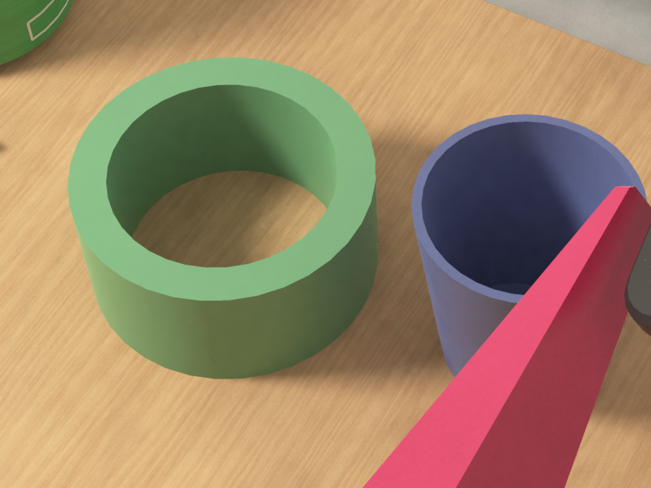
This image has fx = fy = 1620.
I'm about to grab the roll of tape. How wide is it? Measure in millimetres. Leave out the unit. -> 98
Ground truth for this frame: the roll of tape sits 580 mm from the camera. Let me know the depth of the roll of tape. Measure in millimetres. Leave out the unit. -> 580
